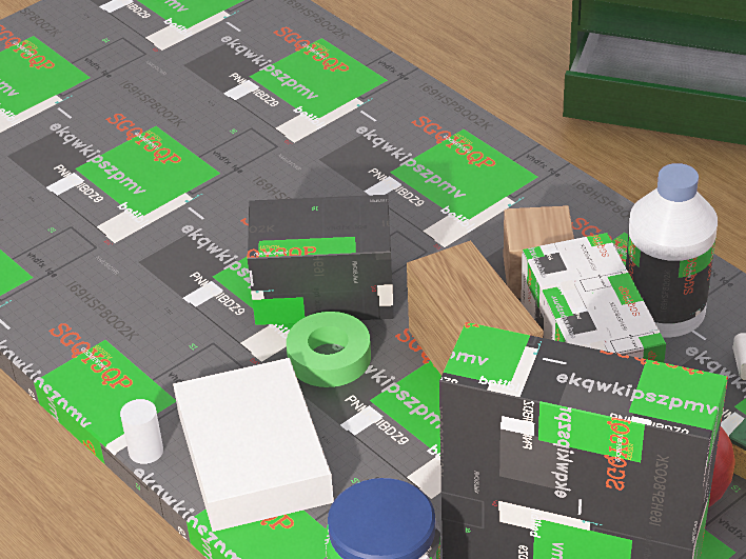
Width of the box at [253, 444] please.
0.09 metres.
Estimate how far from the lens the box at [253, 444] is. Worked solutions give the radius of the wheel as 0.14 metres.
1.28 metres.
